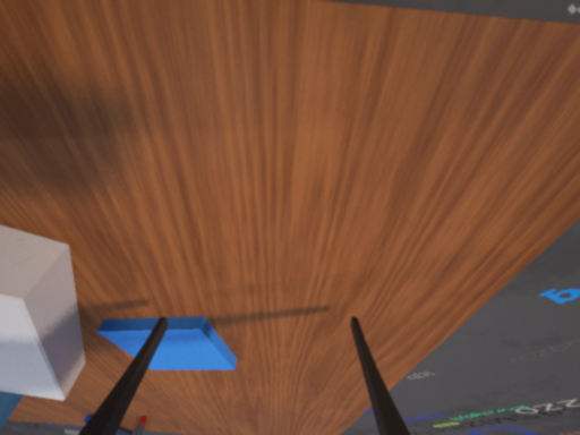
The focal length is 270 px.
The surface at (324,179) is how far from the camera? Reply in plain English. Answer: Maybe 7.1 cm.
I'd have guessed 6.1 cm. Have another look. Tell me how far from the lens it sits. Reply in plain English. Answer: Depth: 7.1 cm.
